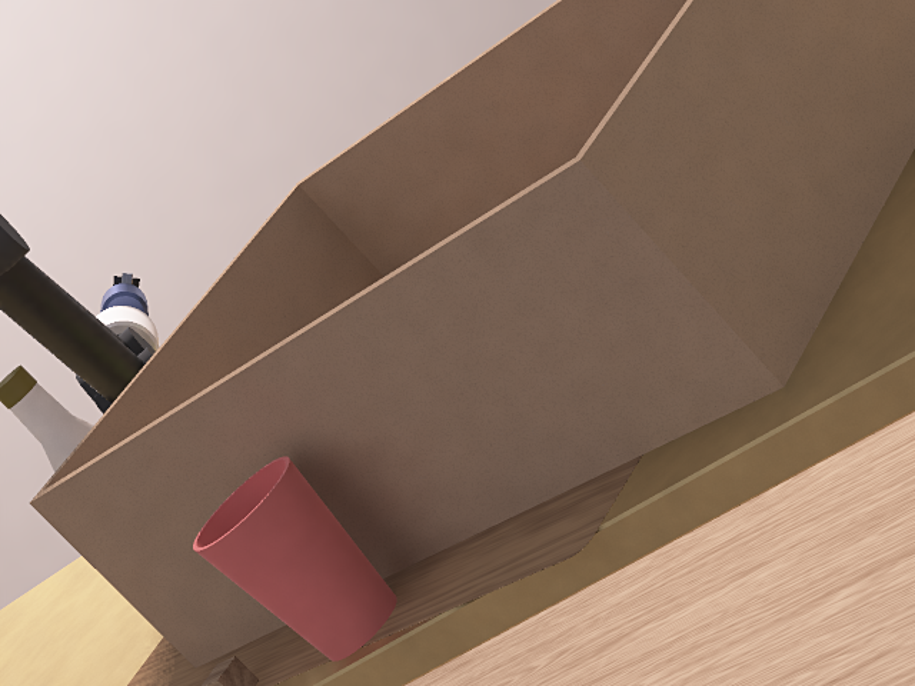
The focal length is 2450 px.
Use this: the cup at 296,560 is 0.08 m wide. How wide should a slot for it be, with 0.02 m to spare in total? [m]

0.1

